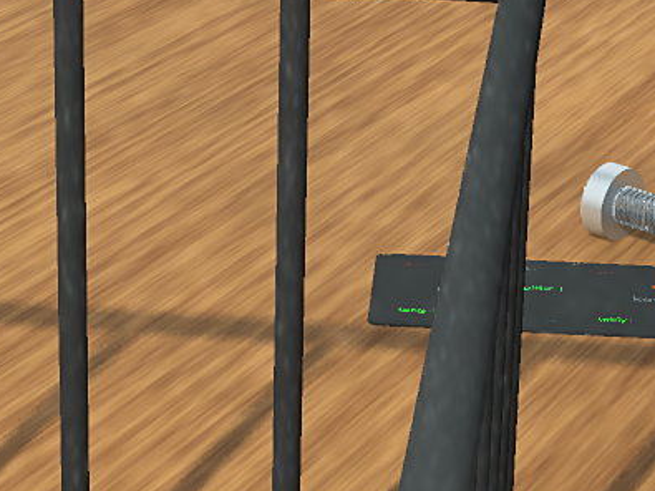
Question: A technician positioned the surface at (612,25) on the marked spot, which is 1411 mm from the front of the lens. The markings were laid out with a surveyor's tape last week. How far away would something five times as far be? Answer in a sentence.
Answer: It works out to 7055 mm.

